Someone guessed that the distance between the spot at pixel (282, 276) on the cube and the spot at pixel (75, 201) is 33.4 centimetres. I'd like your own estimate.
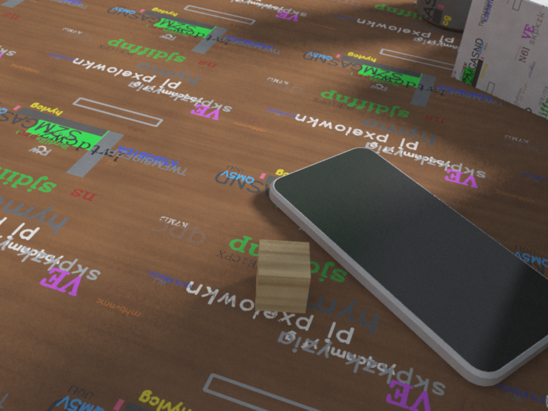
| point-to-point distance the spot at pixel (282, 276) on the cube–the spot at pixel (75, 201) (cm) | 12.3 |
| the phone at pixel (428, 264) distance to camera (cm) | 31.3 |
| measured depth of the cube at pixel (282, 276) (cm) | 28.1 |
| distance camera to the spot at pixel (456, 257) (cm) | 31.8 |
